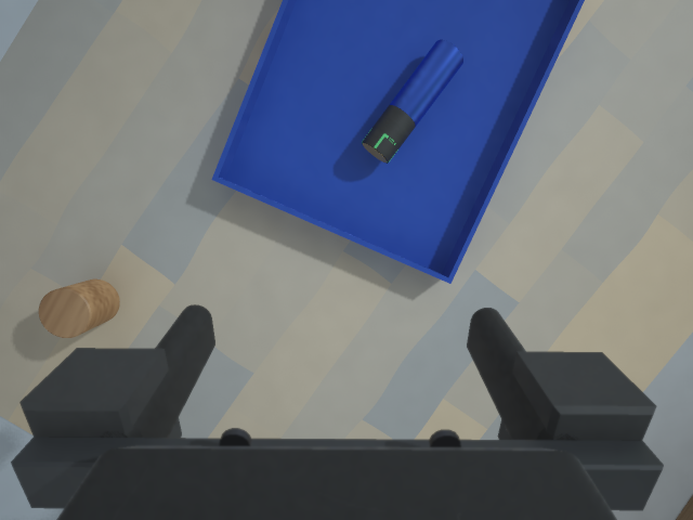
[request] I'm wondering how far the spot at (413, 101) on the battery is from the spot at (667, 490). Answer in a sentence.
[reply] I'd say 1.241 m.
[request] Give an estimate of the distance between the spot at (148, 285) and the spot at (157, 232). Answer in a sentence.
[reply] The distance is about 0.031 m.
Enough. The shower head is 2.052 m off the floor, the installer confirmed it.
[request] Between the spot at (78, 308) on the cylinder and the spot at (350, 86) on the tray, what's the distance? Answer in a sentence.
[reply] I'd say 0.183 m.
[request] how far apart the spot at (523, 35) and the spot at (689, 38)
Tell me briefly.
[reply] Around 0.098 m.
